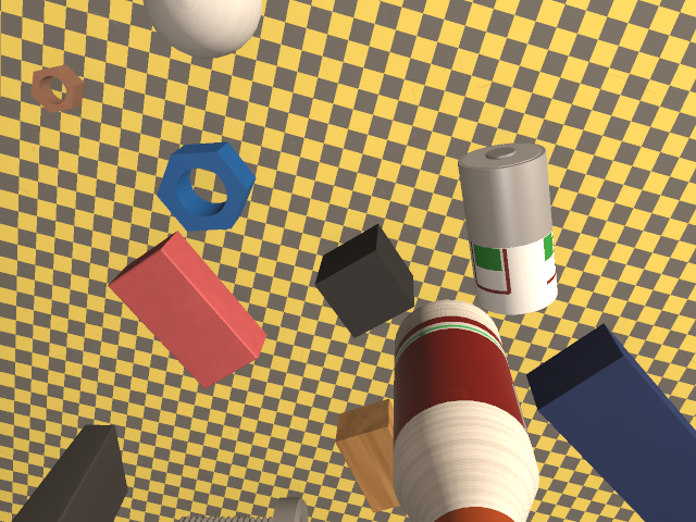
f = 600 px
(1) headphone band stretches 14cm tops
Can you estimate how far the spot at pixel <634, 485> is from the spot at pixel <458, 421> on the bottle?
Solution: 13.5cm.
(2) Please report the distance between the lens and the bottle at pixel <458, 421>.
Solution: 19.6cm.
